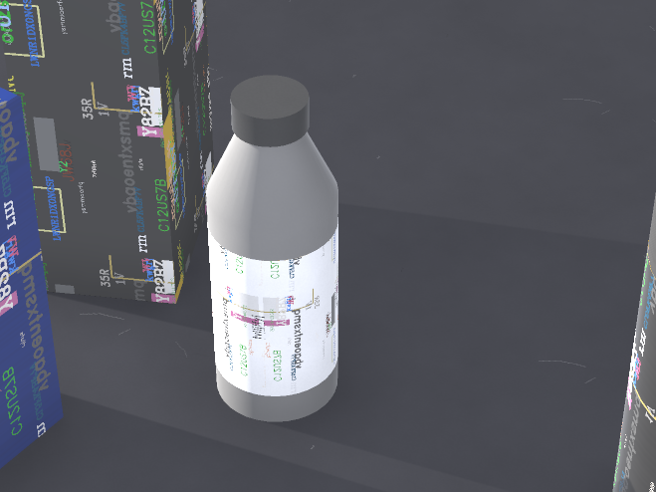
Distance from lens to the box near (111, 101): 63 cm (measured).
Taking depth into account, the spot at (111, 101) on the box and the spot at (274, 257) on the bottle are 9 cm apart.
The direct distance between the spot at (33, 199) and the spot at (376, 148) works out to 23 cm.
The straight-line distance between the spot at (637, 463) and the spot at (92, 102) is 24 cm.
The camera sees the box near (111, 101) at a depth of 63 cm.
